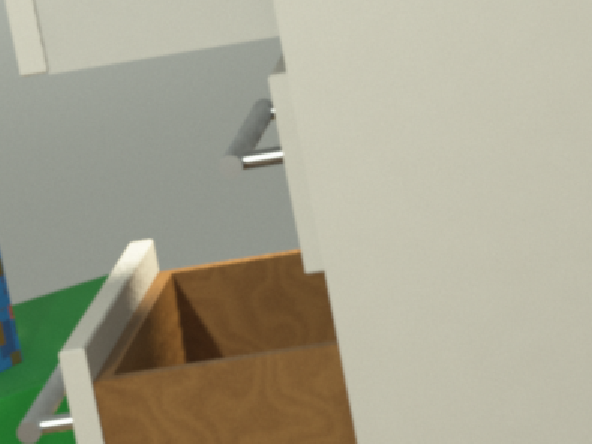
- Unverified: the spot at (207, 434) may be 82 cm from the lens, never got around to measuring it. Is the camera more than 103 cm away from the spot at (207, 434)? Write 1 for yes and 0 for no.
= 1
